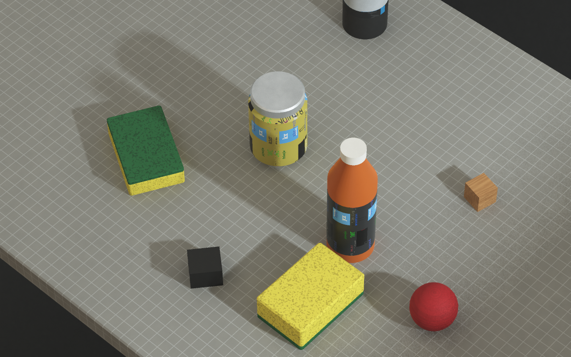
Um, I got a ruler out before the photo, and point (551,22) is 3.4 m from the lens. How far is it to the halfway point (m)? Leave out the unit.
1.7
